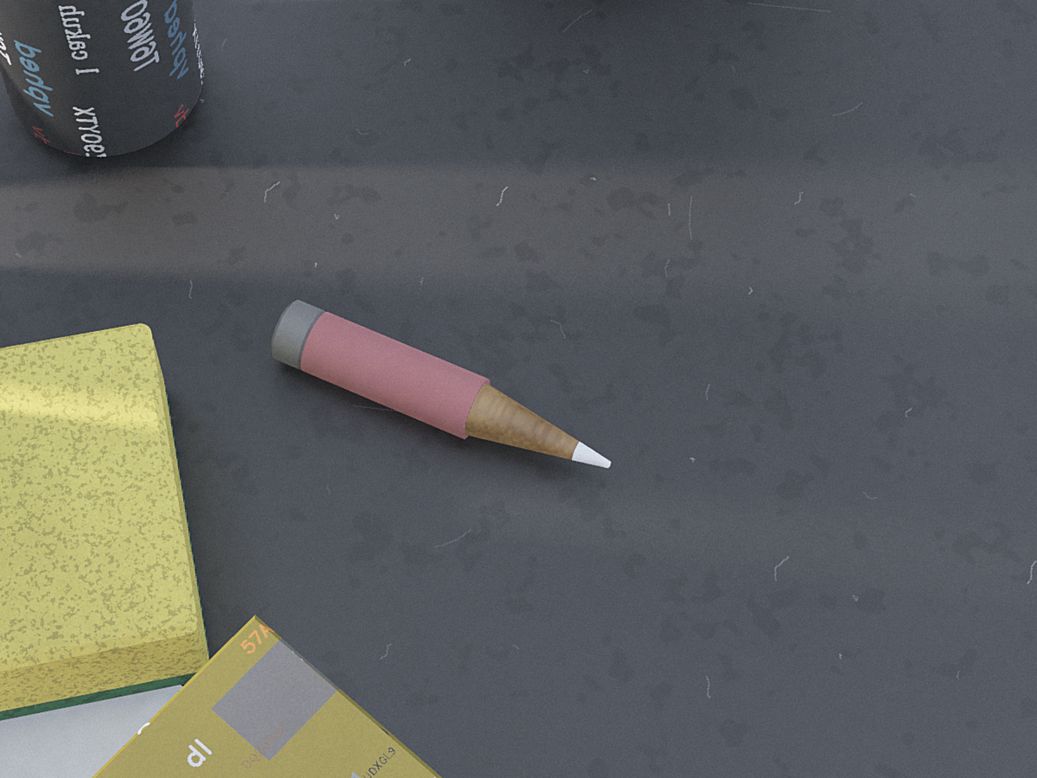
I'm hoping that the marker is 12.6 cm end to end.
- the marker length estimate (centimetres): 10.3
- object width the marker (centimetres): 1.8
